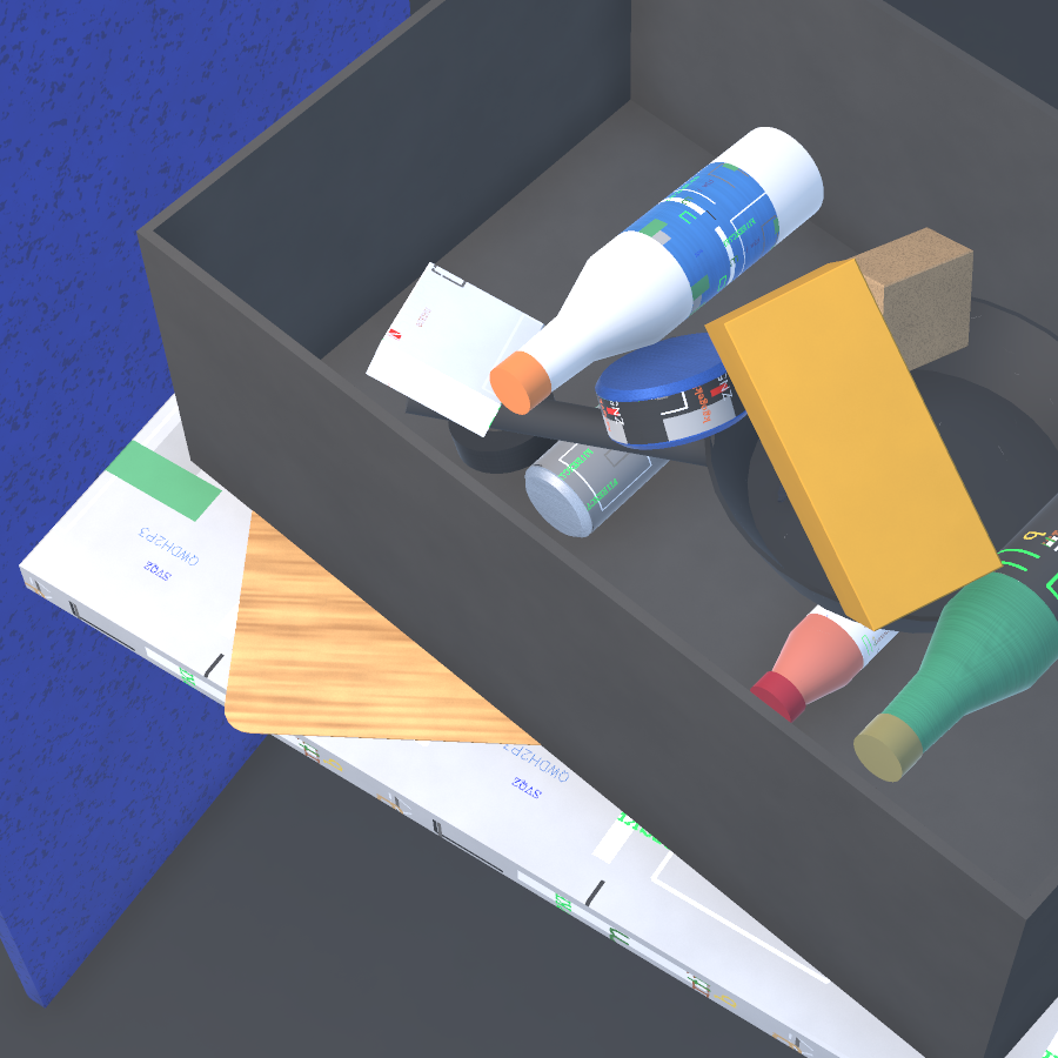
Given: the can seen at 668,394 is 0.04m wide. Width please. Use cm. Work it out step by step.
Real size = 4.0 cm (your figure)
Answer: 4.0 cm
